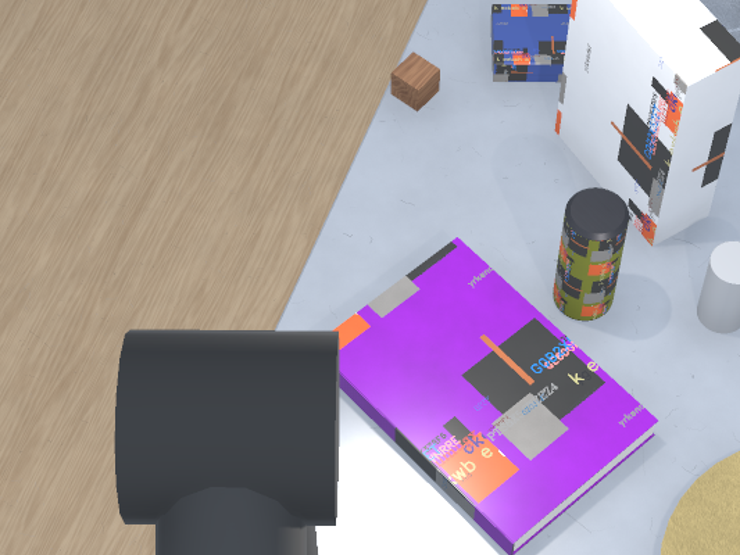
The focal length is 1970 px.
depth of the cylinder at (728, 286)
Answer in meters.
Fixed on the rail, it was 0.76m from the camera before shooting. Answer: 0.76m
